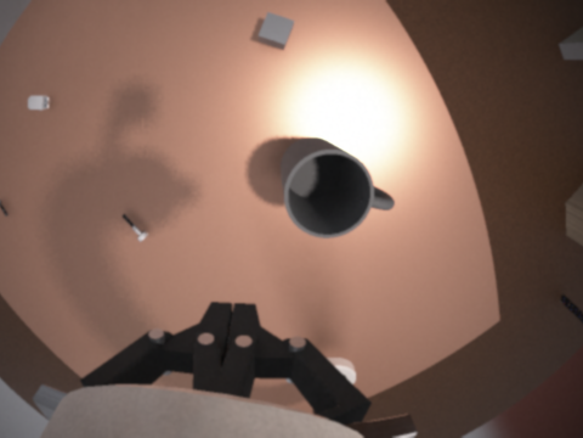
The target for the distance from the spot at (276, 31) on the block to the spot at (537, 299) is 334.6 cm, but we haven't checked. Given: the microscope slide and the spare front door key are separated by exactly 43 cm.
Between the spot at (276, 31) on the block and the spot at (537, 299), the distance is 264.3 cm.
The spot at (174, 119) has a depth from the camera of 26.5 cm.
